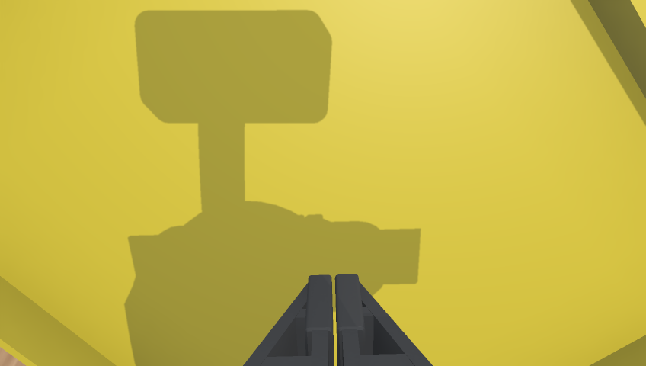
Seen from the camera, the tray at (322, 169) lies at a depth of 16 cm.
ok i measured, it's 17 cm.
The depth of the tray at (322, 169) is 17 cm.
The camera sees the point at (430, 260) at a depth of 18 cm.
